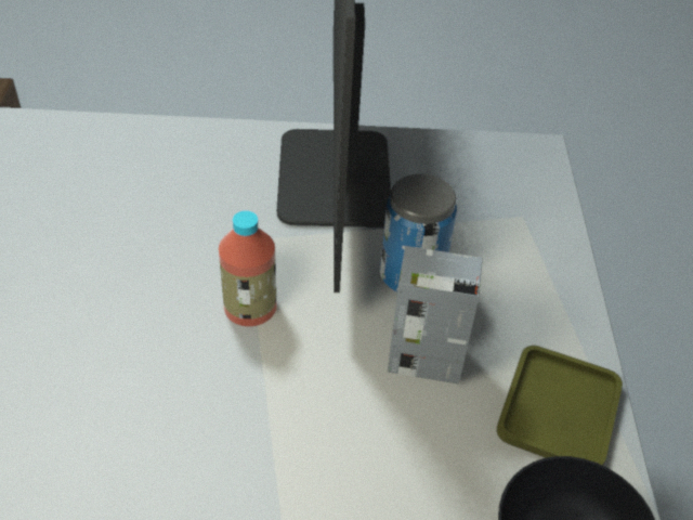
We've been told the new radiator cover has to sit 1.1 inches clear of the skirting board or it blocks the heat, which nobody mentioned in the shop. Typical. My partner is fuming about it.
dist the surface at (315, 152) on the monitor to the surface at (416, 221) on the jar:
13 inches
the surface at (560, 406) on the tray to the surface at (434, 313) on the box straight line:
8 inches
